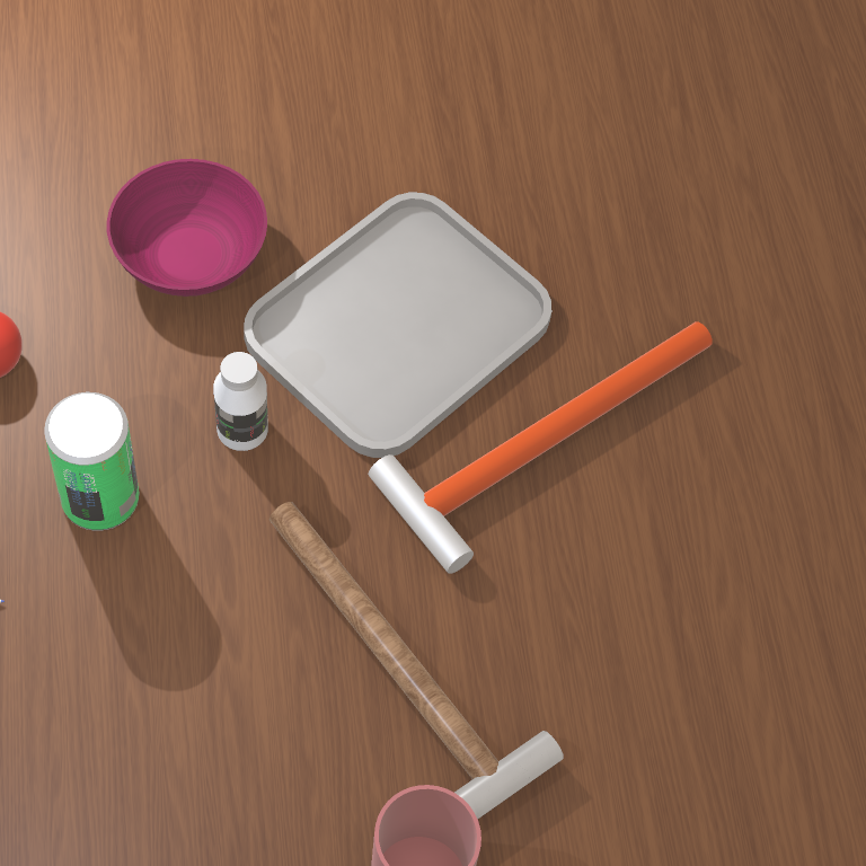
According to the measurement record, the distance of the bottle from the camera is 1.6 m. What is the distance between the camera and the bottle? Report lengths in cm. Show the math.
Distance from the camera = 160.0 cm (given)
So the depth is 160.0 cm.
